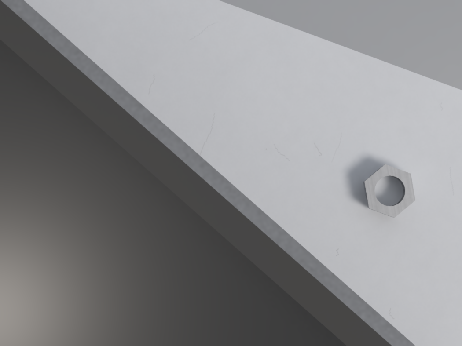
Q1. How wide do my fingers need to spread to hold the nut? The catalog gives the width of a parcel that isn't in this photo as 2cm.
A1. 1.8cm

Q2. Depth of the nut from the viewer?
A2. 45.5cm

